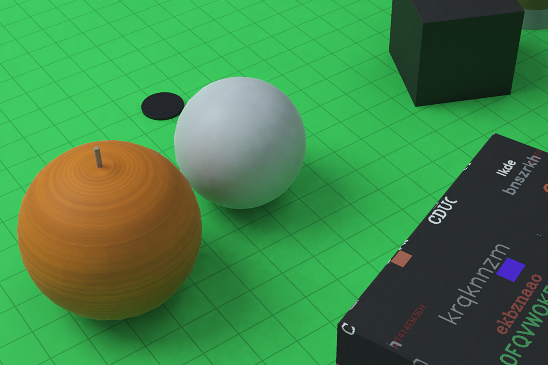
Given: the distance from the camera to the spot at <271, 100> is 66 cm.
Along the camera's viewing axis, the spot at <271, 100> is 66 cm out.
